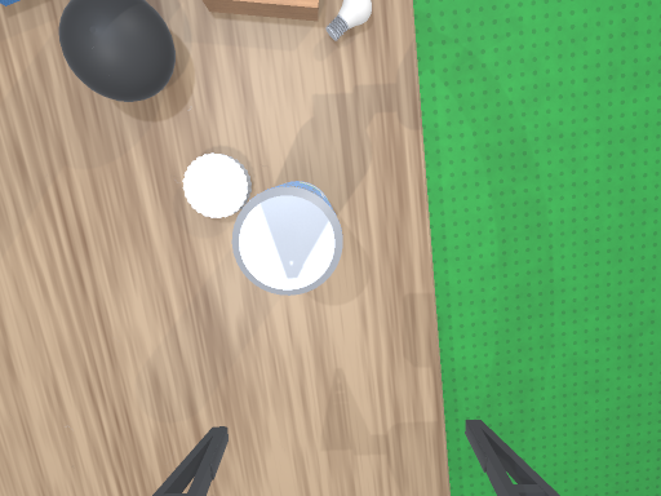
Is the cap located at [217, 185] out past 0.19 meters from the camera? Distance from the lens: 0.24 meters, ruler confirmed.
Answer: Yep
